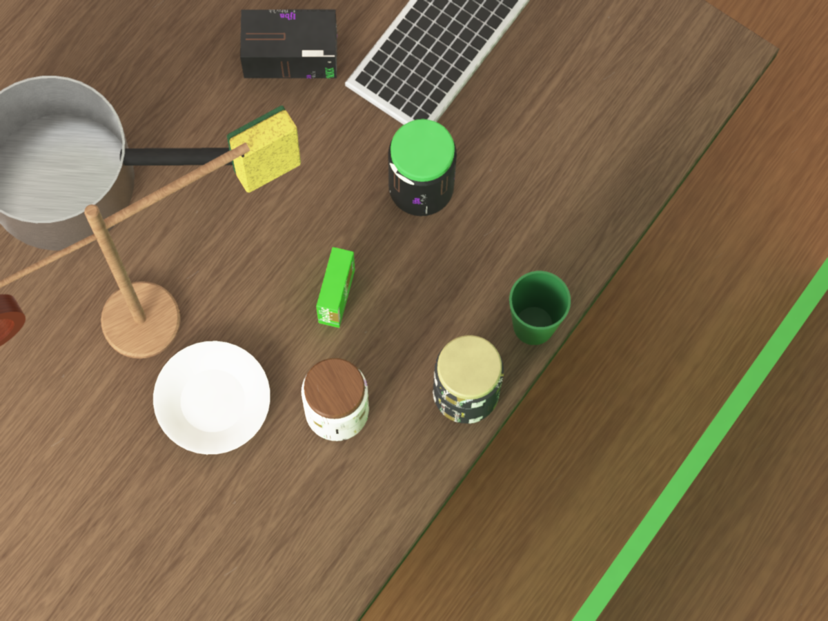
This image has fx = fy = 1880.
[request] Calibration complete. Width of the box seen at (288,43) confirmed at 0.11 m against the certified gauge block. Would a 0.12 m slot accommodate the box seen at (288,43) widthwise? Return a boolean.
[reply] True
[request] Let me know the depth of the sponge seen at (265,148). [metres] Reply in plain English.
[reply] The depth is 1.87 m.
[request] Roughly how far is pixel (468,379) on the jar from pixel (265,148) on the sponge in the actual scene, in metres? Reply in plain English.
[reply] I get 0.33 m.
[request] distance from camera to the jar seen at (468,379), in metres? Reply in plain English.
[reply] 1.99 m.
